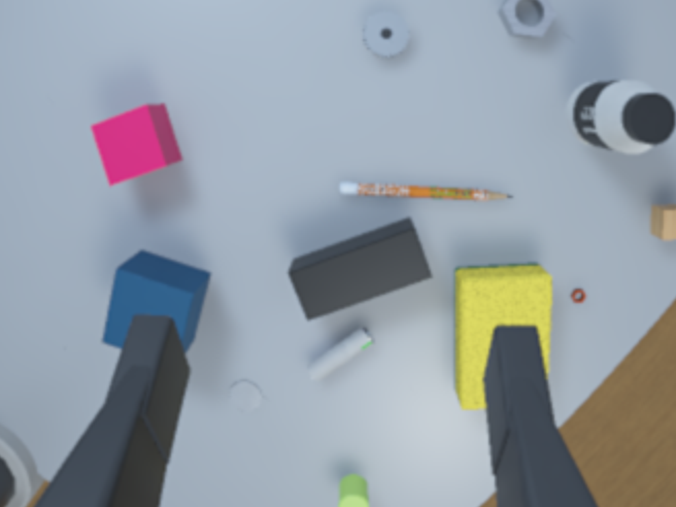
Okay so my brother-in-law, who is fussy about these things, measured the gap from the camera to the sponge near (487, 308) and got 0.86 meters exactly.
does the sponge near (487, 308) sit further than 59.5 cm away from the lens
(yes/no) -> yes
